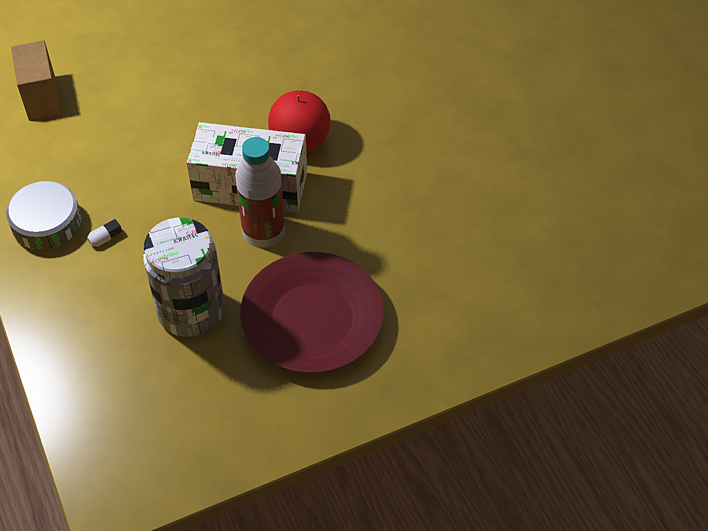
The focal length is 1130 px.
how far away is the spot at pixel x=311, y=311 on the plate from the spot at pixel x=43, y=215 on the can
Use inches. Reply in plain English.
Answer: The distance is about 13.5 inches.
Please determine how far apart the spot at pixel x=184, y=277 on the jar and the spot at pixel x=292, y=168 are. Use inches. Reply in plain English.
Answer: My estimate is 8.8 inches.
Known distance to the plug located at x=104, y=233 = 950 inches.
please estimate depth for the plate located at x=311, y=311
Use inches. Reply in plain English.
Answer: I'd say 51.5 inches.
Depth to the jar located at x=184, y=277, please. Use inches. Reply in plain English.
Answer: Estimated at 47 inches.
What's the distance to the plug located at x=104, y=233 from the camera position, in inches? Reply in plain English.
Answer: It looks closer to 53.4 inches, so I'd double-check that 950 inches.
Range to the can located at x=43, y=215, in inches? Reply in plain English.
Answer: The can located at x=43, y=215 sits about 53 inches away.
